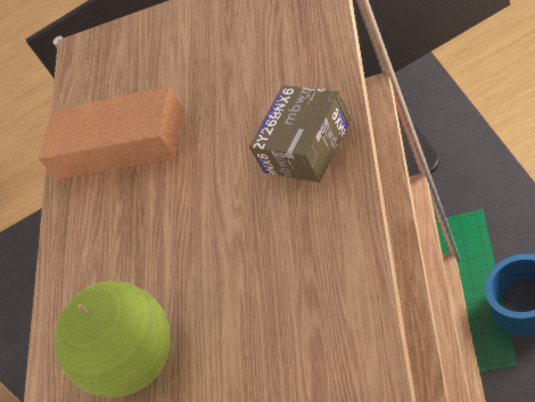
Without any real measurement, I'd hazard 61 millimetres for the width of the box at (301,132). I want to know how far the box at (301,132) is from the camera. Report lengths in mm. 742 millimetres.
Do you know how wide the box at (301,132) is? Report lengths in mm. 60 millimetres.
